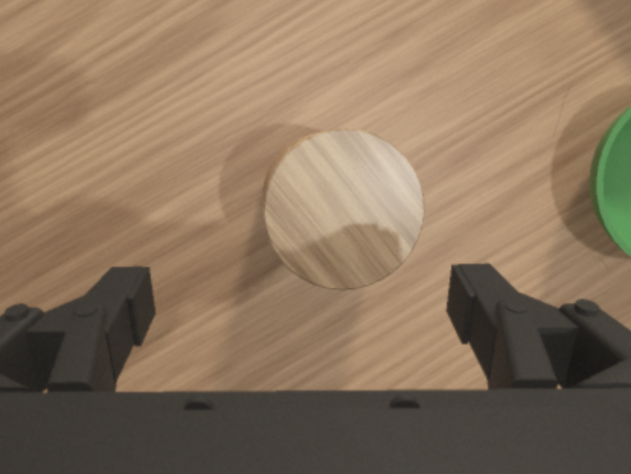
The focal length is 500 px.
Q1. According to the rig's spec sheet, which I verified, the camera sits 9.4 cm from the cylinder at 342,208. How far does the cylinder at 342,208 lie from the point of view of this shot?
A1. I'll go with the given 9.4 cm.

